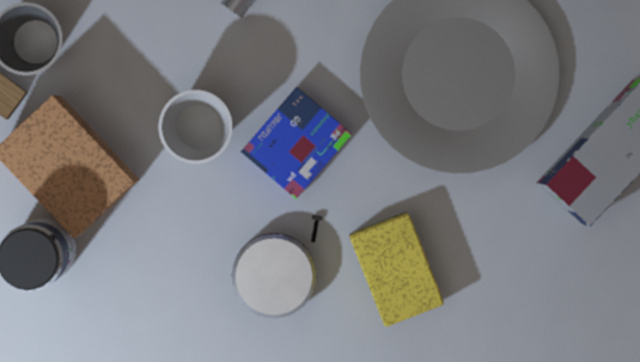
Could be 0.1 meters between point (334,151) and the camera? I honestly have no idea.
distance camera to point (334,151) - 2.12 meters
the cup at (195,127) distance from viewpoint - 2.14 meters
